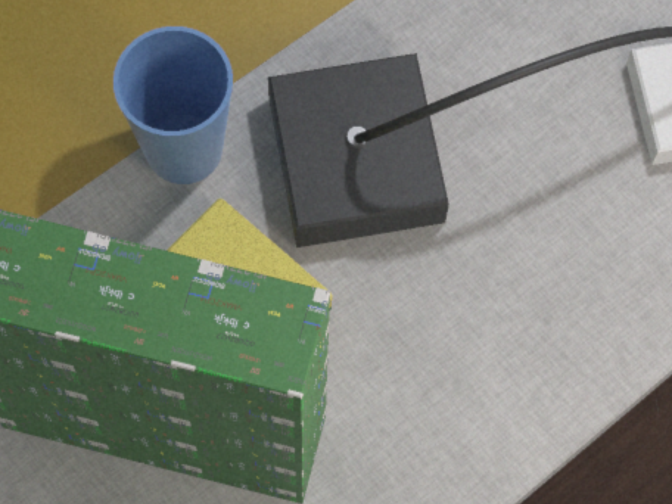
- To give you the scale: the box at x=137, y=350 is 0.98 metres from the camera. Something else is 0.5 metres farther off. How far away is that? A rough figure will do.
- That would be 1.48 metres.
